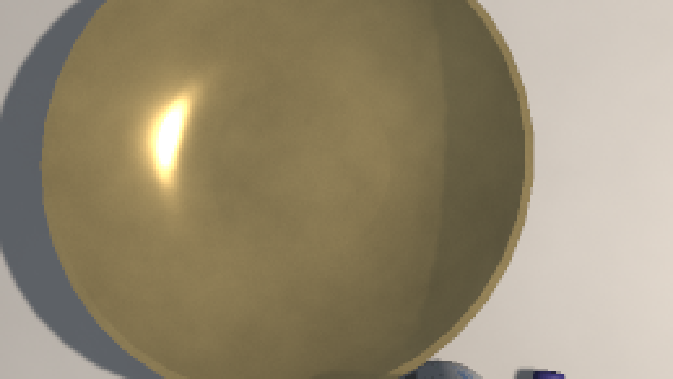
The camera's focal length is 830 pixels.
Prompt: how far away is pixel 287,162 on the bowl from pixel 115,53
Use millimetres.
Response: 77 mm

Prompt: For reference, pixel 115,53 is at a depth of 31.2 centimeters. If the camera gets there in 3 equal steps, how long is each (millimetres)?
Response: 104 mm

